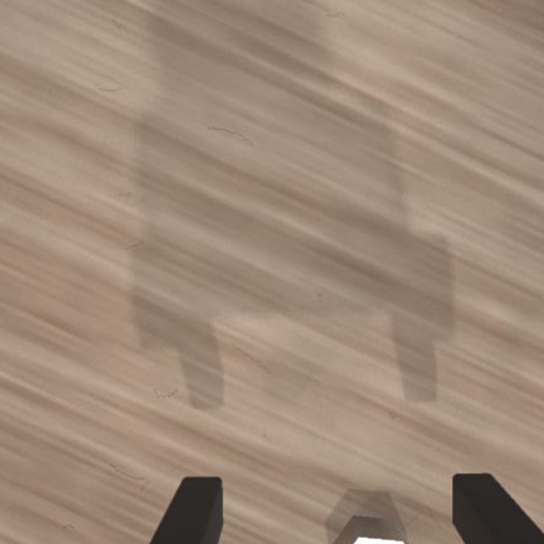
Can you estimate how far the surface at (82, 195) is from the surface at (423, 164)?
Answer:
Approx. 12.6 cm
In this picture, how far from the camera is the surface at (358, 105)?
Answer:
Approx. 15.5 cm
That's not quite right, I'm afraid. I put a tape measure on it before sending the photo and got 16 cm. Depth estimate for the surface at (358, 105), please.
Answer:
16 cm
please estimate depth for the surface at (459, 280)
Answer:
Approx. 15.8 cm
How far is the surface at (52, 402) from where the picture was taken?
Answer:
Approx. 16.3 cm
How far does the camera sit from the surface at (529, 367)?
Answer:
Approx. 15.6 cm
